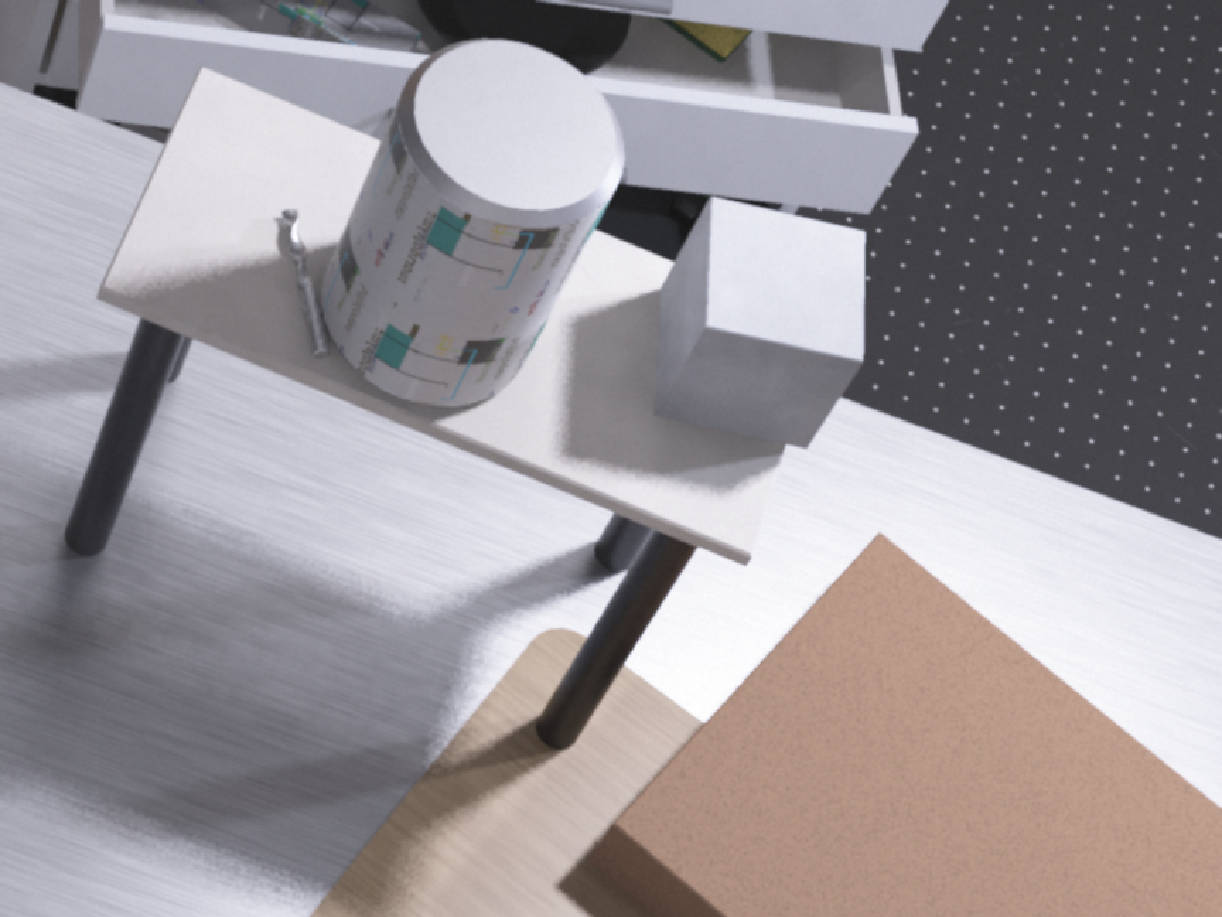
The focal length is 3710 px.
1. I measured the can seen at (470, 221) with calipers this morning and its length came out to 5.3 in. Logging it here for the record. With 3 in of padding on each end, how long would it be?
11.3 in.
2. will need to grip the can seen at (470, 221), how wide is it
3 in.
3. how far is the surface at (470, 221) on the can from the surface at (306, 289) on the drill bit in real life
4.5 in.
